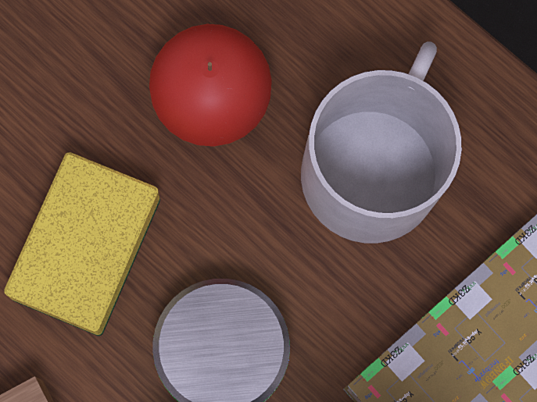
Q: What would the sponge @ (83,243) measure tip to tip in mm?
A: 100 millimetres
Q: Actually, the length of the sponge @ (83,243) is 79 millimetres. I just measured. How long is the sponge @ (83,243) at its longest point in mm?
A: 79 millimetres
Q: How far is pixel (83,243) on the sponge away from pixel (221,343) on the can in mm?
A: 85 millimetres
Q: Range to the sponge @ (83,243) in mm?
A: 672 millimetres
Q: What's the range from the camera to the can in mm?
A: 659 millimetres
